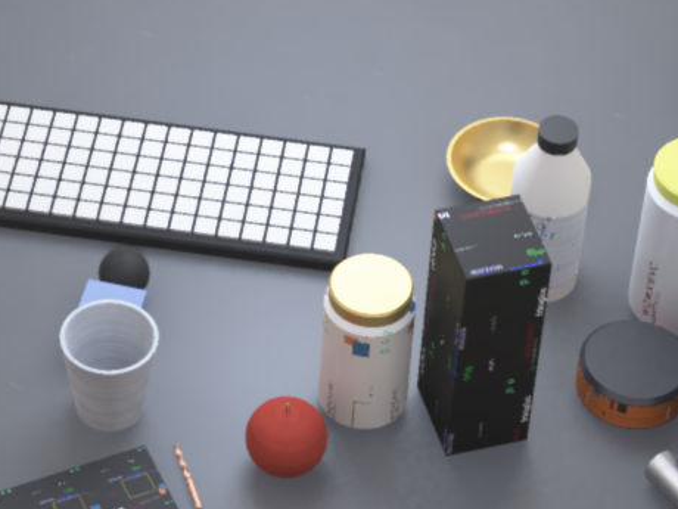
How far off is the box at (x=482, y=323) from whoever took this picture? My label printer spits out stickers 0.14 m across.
2.19 m
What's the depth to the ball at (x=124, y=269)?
2.35 m
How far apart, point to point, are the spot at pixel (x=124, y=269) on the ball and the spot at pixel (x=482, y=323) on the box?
0.31 m
